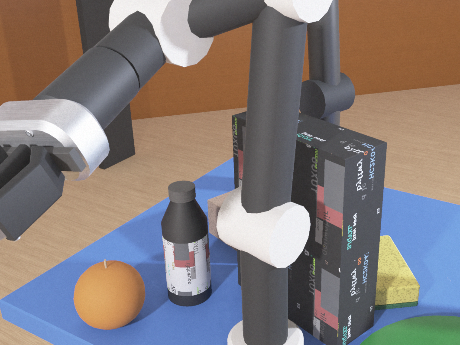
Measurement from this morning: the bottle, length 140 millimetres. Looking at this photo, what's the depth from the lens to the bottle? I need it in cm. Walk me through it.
Actual size = 14.0 cm (as stated)
Opposite edges: (181, 180), (190, 306)
Apparent size = sqrt((190 - 181)^2 + (306 - 180)^2) = 126 px
Focal length: about 590 px
Depth = focal length * actual size / apparent size = 590 * 14.0 / 126 = 65.6 cm
